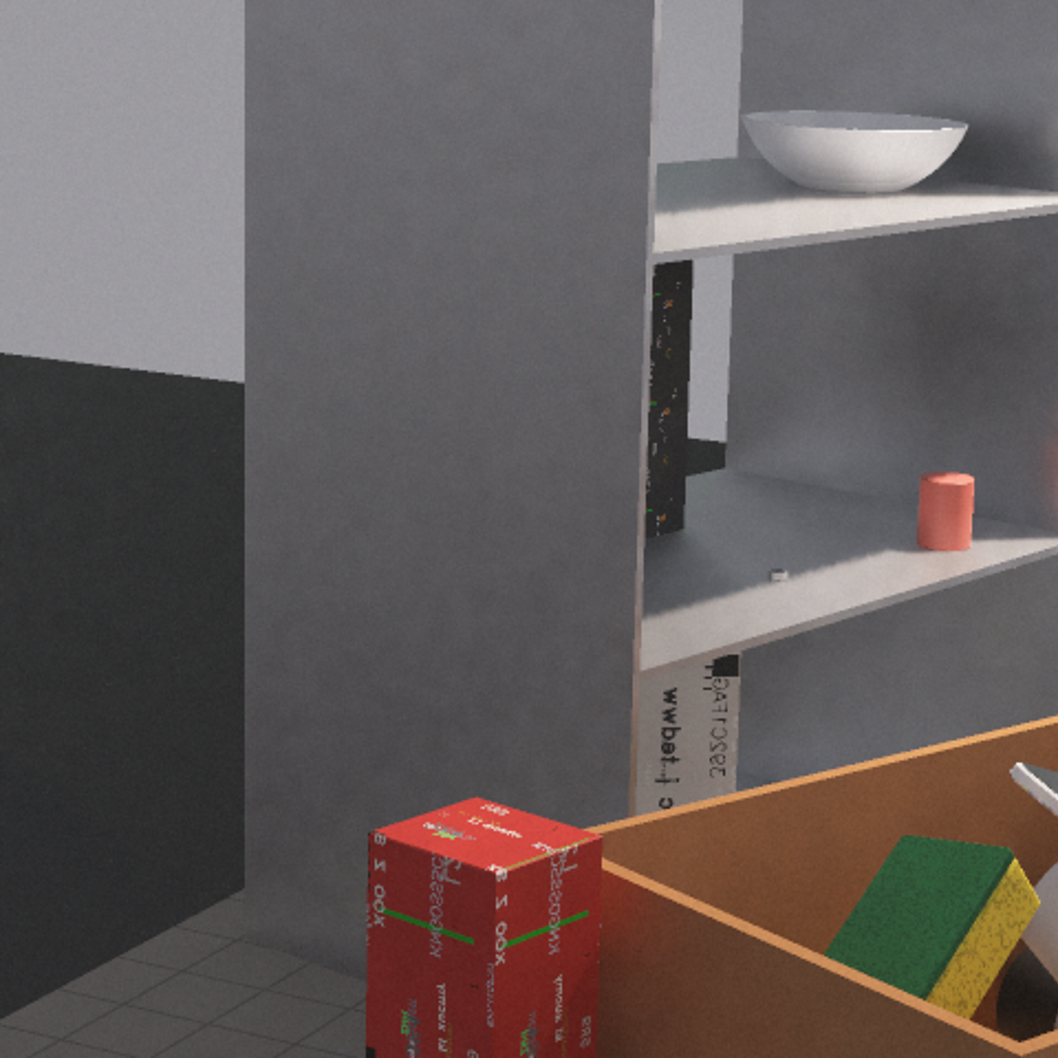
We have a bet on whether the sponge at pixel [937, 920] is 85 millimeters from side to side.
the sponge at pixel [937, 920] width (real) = 67 millimeters
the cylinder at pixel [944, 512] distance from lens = 1679 millimeters
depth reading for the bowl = 1631 millimeters
